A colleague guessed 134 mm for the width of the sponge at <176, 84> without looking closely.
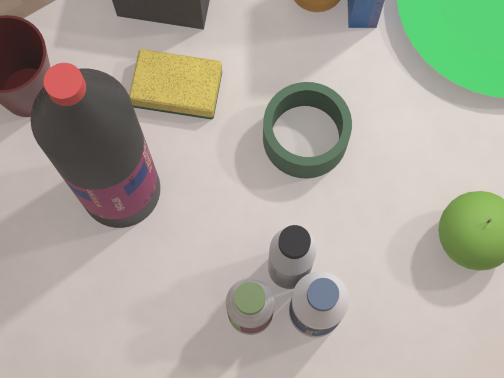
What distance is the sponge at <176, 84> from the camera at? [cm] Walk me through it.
True size ≈ 6.6 cm
Edges: (171, 113), (180, 54)
Apparent size = √((180 − 171)² + (113 − 54)²) = 60 px
Focal length ≈ 900 px
Depth = focal length × true size / apparent size = 900 × 6.6 / 60 = 99.0 cm
